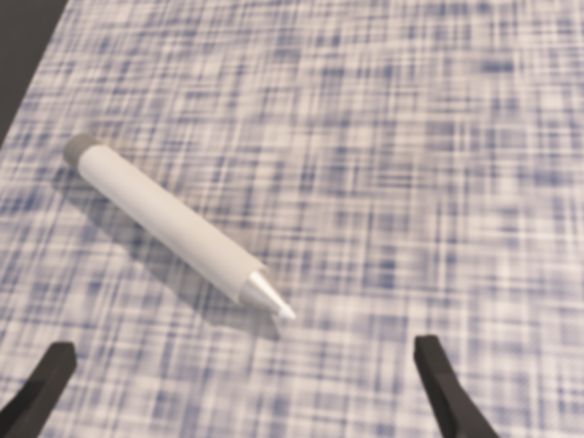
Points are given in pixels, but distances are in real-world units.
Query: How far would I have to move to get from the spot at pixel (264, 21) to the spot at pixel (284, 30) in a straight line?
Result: About 1.4 cm.
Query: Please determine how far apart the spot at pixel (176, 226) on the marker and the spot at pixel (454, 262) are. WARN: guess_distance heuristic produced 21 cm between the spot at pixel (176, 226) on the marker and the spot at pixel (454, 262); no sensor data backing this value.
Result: About 10.3 cm.
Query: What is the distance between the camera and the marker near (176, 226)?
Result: About 22.5 cm.
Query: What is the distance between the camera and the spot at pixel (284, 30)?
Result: About 29 cm.
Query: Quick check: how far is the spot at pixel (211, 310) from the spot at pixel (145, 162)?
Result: About 8.1 cm.
